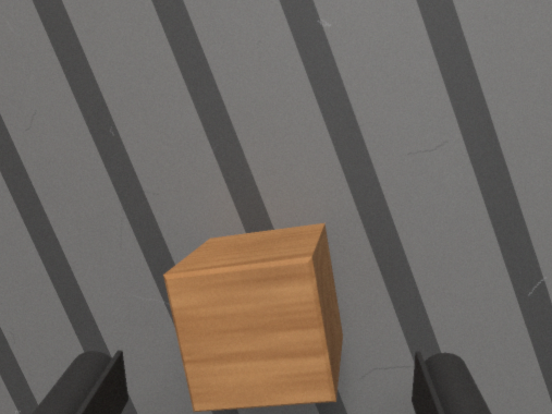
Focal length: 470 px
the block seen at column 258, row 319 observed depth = 12.1cm.
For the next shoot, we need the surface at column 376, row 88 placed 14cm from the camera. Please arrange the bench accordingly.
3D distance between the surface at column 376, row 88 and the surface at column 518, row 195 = 5.5cm.
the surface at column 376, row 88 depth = 14.3cm.
